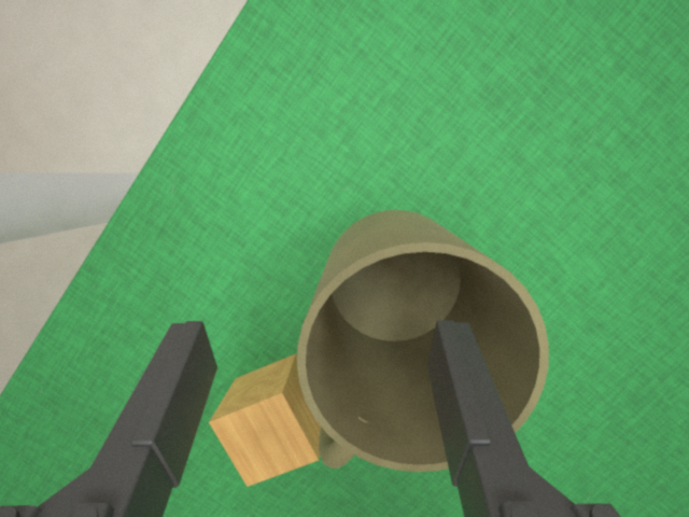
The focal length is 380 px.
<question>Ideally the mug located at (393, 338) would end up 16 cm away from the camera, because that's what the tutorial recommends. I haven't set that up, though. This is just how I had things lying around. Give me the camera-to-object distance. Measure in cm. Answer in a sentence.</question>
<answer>The depth is 24.3 cm.</answer>
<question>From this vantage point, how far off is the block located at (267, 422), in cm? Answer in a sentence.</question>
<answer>That's 21.2 cm.</answer>
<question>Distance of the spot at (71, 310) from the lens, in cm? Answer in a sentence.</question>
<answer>I'd say 25.3 cm.</answer>
